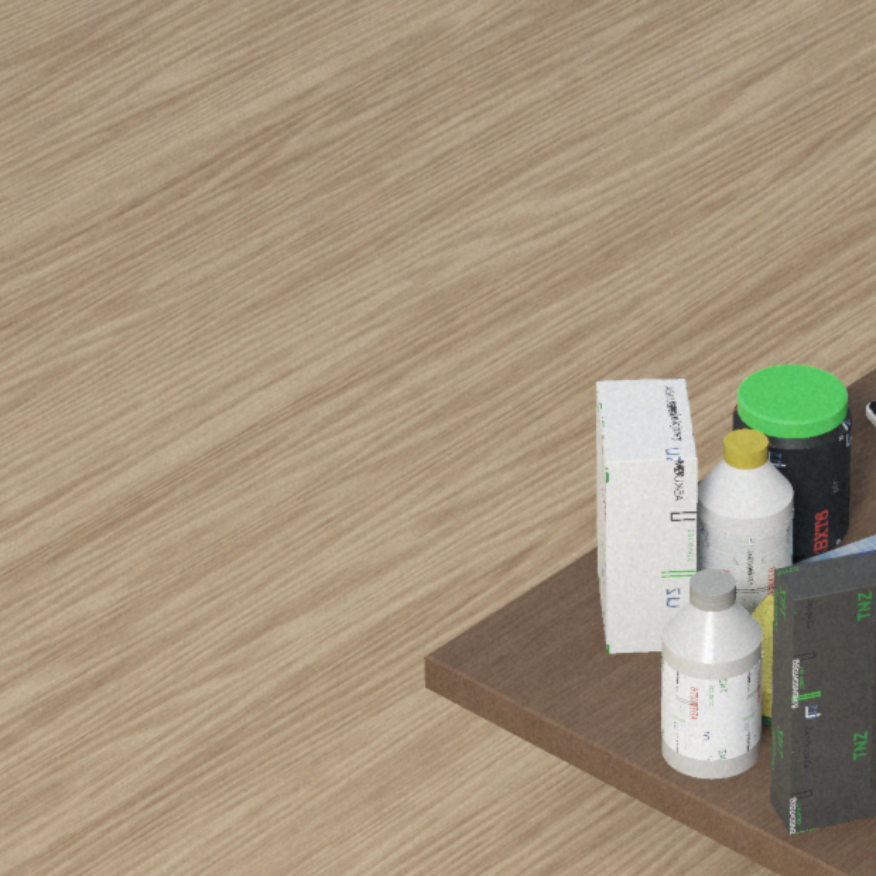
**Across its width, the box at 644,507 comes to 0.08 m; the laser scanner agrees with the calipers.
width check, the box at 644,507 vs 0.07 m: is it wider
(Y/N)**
Y

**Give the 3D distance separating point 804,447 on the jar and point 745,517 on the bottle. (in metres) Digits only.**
0.11

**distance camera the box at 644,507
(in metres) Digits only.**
4.01

